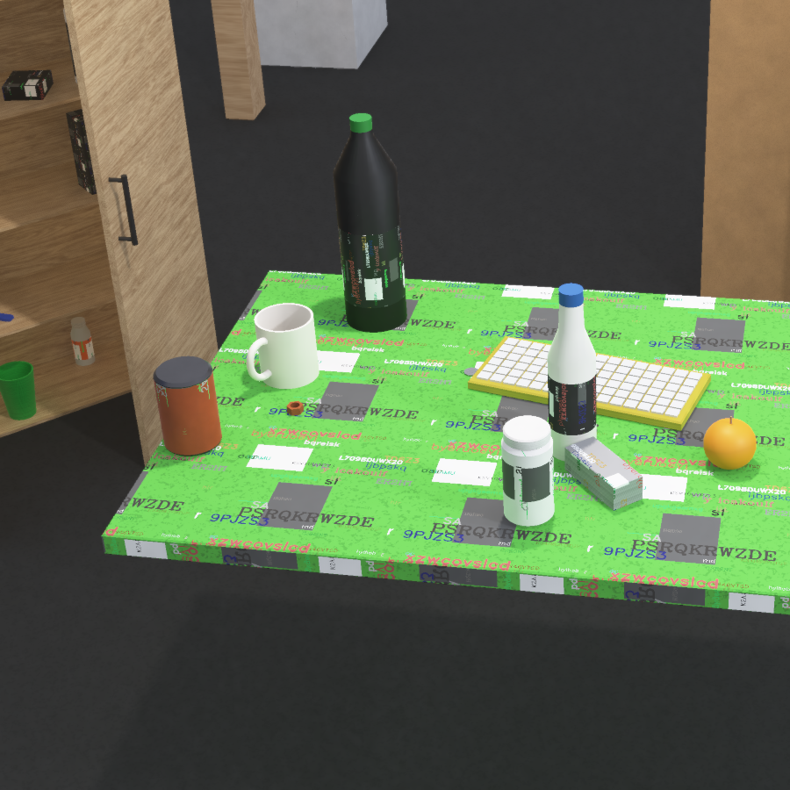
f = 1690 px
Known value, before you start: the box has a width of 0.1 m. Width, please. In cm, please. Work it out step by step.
True span ≈ 10.0 cm, as given
No estimate is needed, so the answer is 10.0 cm.
